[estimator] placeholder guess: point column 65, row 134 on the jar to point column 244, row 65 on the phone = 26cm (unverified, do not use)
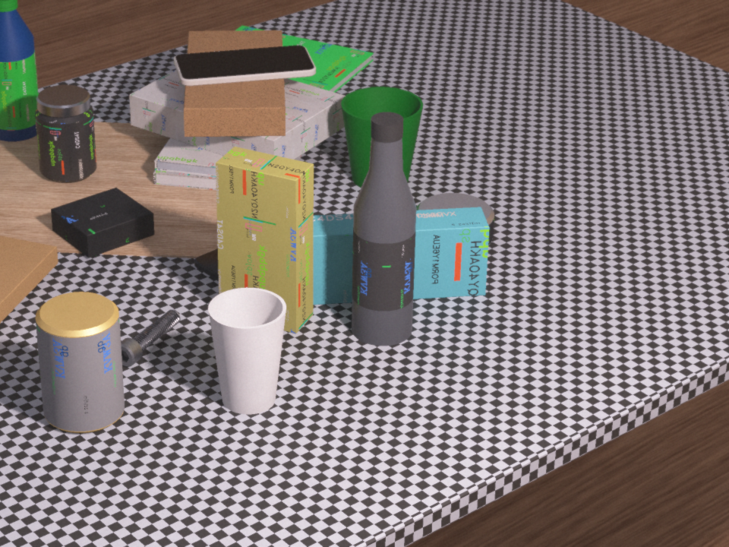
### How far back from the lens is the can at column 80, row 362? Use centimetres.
163

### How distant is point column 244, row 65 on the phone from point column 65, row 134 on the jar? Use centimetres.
22

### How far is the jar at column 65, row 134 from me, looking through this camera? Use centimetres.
205

